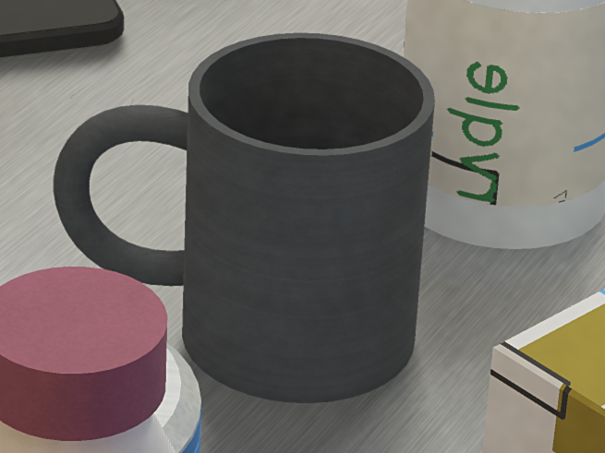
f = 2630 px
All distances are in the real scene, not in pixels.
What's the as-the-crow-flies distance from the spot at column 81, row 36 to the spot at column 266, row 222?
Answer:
208 mm.
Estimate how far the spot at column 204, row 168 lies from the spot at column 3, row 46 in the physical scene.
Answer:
194 mm.
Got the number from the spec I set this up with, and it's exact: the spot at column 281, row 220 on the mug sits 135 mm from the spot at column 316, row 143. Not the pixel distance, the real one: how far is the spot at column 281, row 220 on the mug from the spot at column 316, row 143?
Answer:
135 mm.
